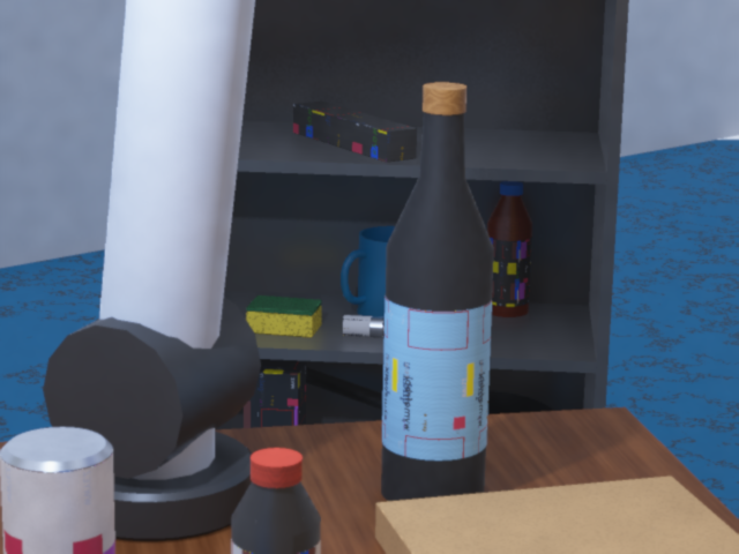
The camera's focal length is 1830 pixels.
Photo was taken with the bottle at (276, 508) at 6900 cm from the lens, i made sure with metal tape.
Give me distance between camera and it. About 105.7 cm, going by the photo. Is 6900 cm a typo?
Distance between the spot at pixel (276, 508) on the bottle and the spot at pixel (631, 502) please 31.4 cm.
